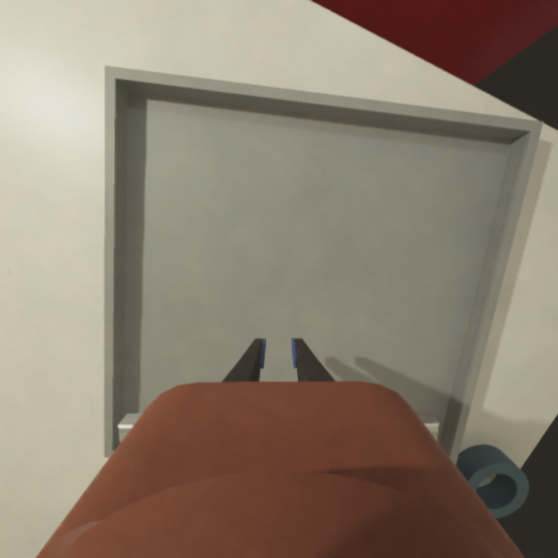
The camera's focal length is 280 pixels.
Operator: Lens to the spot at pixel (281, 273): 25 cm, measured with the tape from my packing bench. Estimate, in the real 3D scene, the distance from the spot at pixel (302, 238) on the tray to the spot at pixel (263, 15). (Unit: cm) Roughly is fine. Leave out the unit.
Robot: 17
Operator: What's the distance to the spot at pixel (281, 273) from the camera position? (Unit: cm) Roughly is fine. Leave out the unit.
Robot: 25
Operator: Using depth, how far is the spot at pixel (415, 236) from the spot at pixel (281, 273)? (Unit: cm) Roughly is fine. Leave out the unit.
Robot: 12
